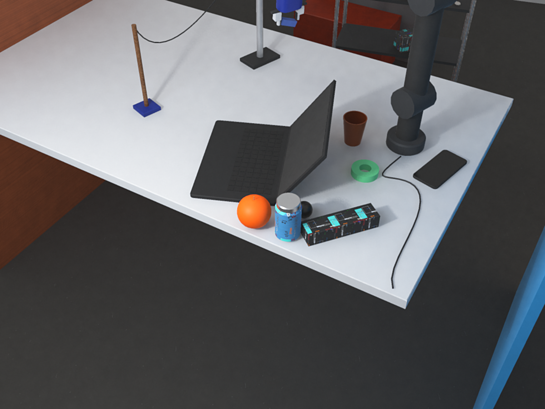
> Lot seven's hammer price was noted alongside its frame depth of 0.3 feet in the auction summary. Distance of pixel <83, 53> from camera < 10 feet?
Yes
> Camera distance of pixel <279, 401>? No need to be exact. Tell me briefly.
Somewhere near 7 feet.
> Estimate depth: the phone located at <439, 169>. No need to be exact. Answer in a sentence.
It's about 5 feet away.
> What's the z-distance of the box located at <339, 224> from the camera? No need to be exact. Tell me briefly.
5 feet from the camera.
